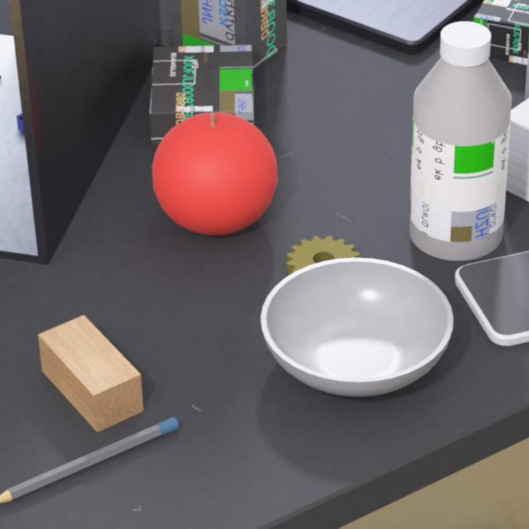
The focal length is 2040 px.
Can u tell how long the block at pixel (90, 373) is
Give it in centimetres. 7.2 cm
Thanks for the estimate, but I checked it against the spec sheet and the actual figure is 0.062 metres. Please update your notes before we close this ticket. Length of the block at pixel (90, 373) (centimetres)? 6.2 cm
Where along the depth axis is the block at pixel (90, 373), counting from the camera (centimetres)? 100.9 cm
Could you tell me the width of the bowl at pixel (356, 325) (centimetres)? 9.7 cm
